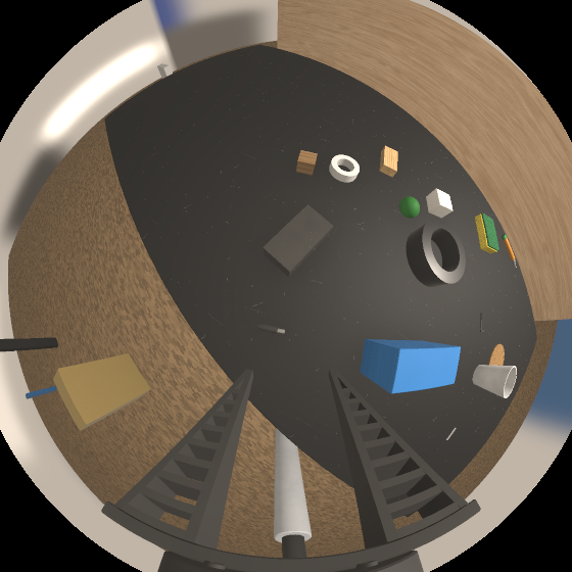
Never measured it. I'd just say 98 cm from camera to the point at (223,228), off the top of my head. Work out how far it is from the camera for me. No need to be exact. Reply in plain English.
Estimated at 29 cm.
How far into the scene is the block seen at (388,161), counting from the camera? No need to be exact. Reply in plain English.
Maybe 30 cm.
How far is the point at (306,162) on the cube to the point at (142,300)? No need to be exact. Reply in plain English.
Just about 137 cm.
